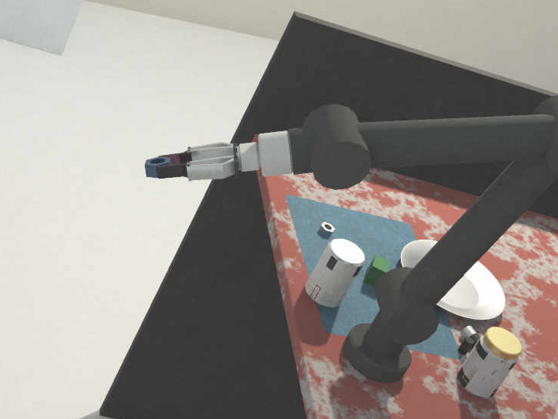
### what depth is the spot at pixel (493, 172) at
336 cm

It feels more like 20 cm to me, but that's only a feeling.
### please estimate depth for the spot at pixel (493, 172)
336 cm

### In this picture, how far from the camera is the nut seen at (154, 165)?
231 cm

